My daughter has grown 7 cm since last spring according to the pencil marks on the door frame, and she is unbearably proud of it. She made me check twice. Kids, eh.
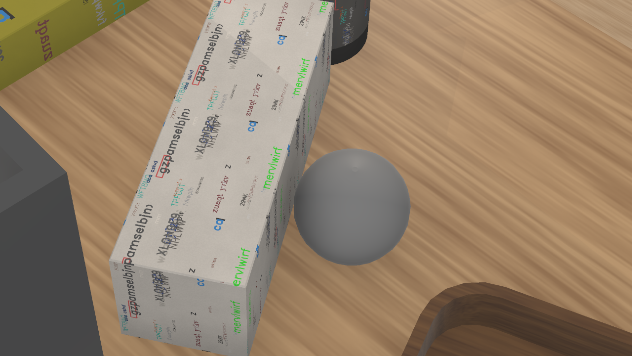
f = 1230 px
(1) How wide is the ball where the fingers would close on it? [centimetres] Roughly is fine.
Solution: around 7 cm
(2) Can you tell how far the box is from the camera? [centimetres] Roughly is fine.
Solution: around 66 cm
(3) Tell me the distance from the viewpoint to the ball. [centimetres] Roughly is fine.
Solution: around 67 cm
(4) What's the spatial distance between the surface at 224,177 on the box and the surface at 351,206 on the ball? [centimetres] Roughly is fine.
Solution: around 7 cm
